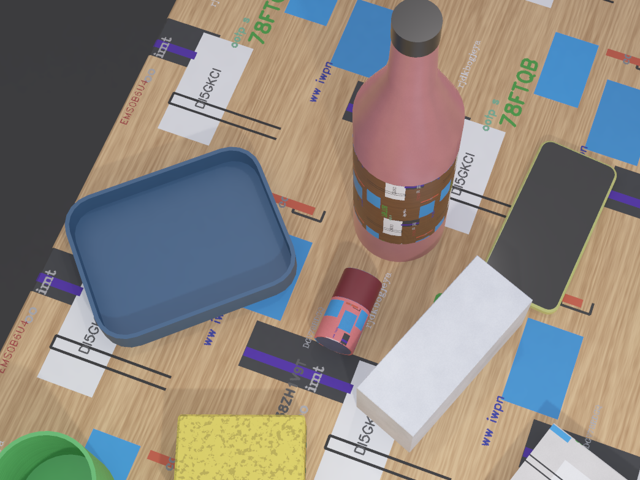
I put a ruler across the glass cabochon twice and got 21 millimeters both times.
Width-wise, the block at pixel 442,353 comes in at 61 millimeters.
